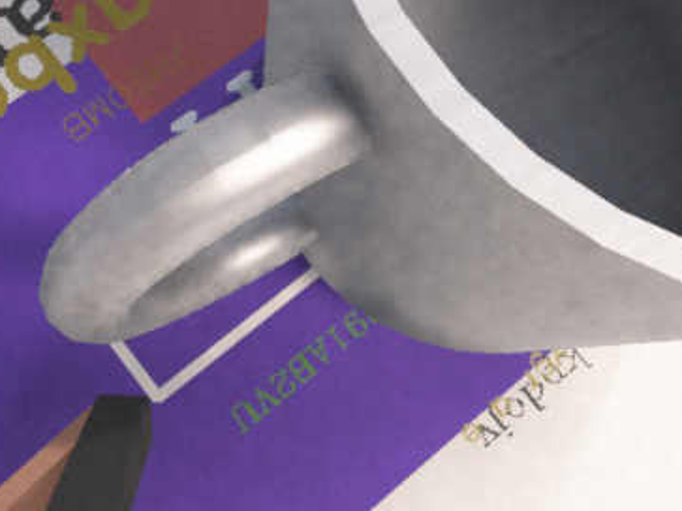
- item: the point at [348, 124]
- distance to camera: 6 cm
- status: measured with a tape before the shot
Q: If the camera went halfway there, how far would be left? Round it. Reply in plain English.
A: It works out to 3 cm.
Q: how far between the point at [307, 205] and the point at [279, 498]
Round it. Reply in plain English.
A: Taking depth into account, the point at [307, 205] and the point at [279, 498] are 5 cm apart.
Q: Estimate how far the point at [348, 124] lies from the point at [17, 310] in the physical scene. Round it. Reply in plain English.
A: A string stretched from the point at [17, 310] to the point at [348, 124] would measure 8 cm.
